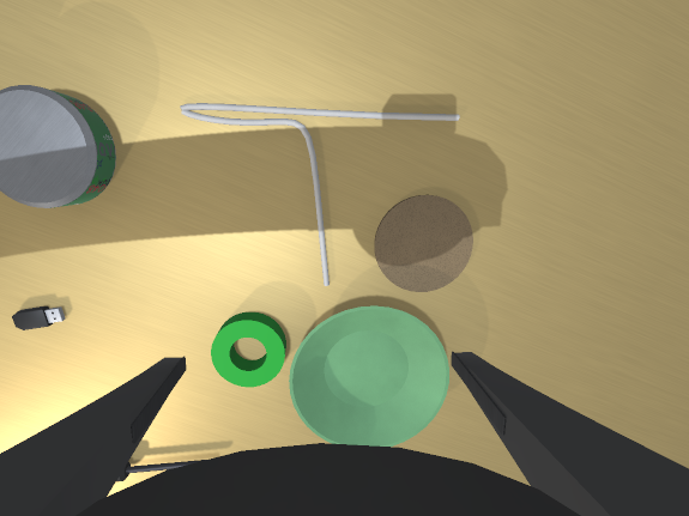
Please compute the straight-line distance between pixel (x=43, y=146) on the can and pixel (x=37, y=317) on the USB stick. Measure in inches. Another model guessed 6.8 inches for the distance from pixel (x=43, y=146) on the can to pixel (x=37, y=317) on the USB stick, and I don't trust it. about 5.9 inches
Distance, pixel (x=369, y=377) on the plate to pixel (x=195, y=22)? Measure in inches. about 13 inches
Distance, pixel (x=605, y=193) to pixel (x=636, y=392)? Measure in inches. about 8.1 inches
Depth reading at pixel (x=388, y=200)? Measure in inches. about 12.2 inches
